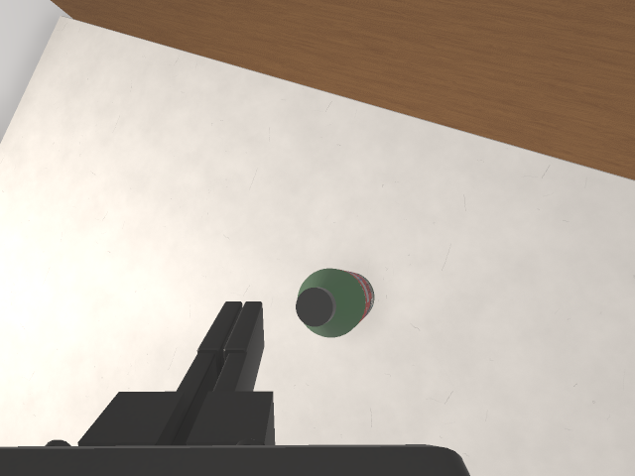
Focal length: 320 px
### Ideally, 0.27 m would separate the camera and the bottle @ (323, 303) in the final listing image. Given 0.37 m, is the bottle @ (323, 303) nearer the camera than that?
yes

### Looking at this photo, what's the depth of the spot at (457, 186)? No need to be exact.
0.41 m

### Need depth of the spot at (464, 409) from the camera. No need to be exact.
0.38 m

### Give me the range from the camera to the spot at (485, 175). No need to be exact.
0.4 m

